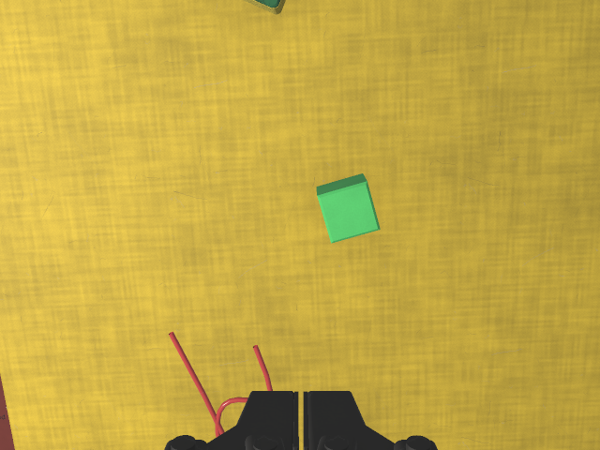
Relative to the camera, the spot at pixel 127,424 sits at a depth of 392 millimeters.
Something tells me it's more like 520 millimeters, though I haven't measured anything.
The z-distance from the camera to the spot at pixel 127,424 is 392 millimeters.
